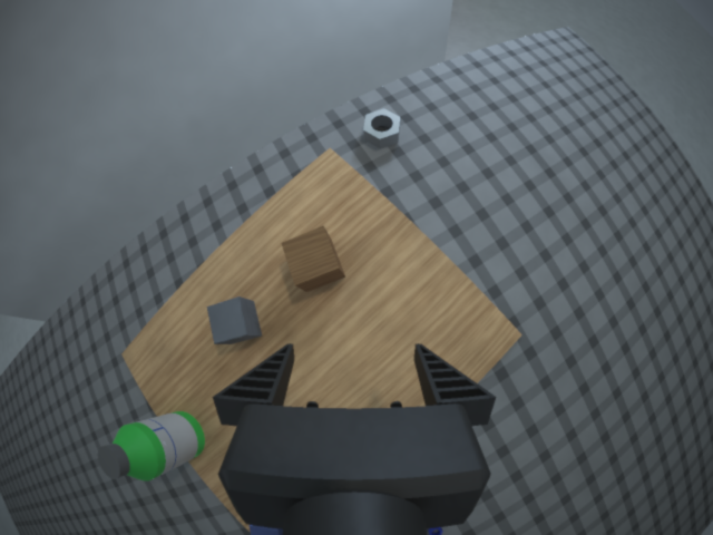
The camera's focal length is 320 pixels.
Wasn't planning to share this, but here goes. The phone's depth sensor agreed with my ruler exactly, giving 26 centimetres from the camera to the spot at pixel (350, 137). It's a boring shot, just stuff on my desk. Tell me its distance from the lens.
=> 26 centimetres
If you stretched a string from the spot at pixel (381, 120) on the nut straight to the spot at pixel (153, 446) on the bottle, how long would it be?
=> 30.2 centimetres
